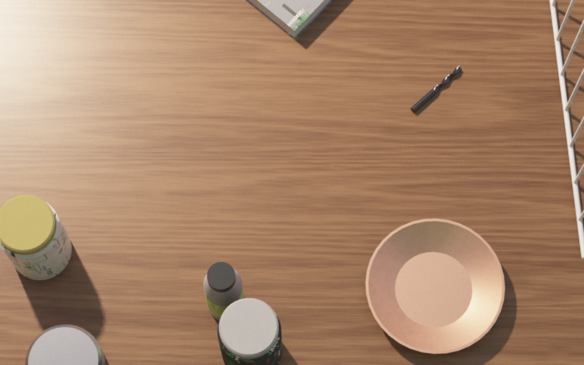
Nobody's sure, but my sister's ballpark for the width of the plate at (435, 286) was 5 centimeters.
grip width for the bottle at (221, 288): 5 centimeters
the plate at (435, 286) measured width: 16 centimeters
